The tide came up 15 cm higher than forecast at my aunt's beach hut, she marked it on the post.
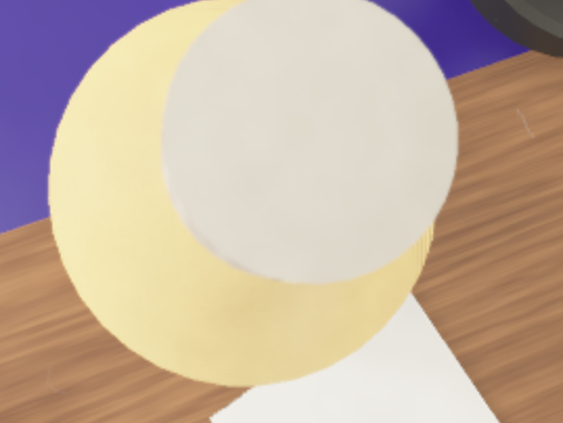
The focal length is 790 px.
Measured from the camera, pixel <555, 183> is 27.5 cm away.
